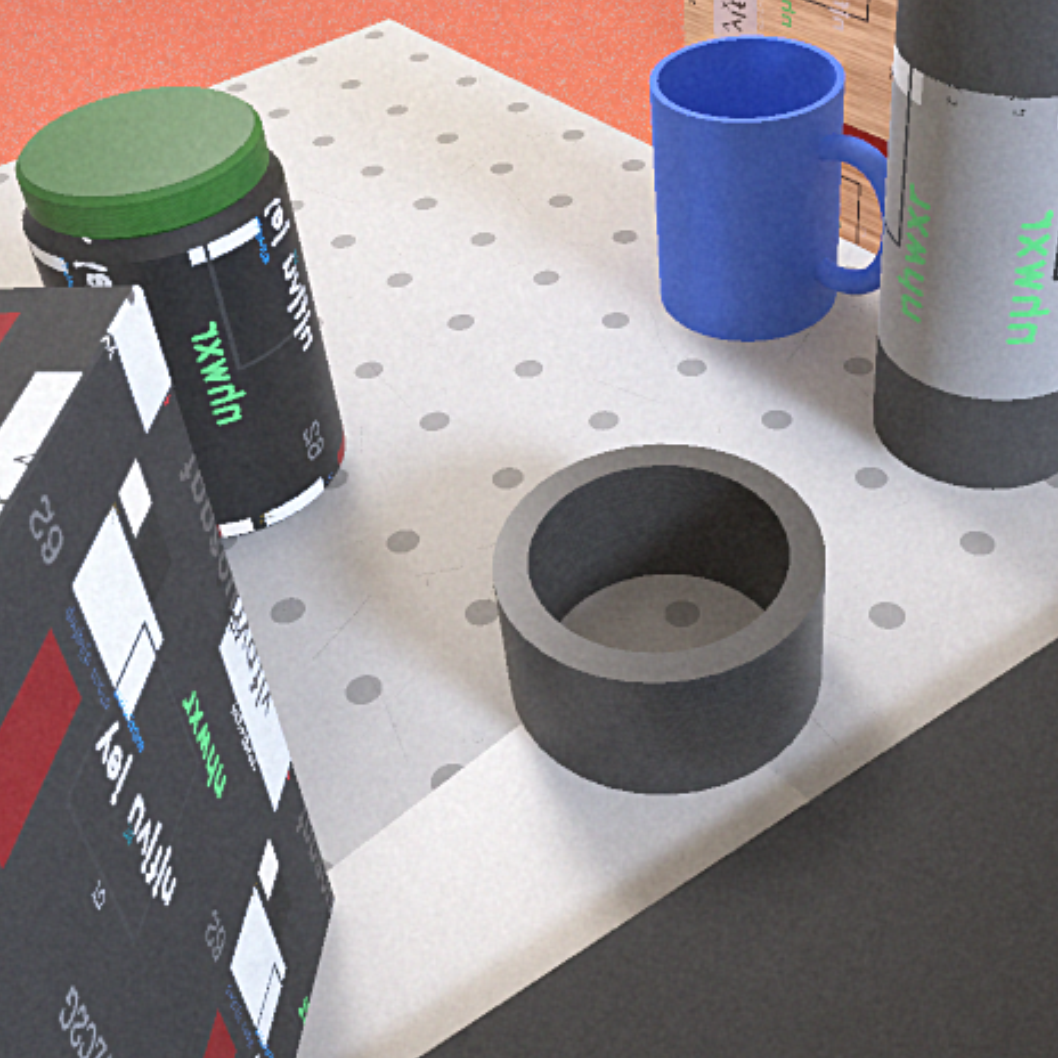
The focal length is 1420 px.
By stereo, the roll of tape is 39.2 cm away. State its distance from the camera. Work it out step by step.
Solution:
Distance from the camera = 39.2 cm (your figure)
No estimate is needed, so the answer is 39.2 cm.
